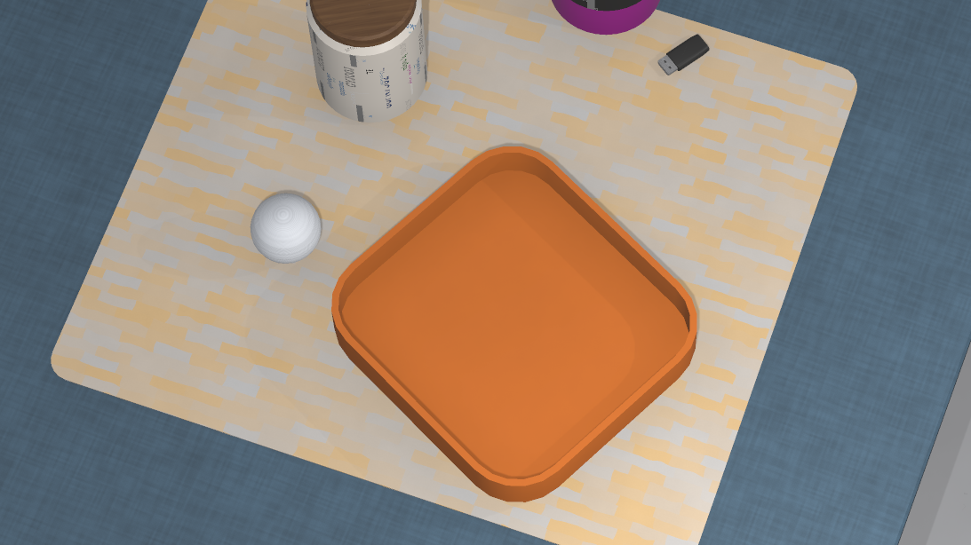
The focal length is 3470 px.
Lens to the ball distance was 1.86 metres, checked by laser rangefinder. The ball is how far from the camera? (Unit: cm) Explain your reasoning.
Distance = 186.0 cm (given)
So the depth is 186.0 cm.
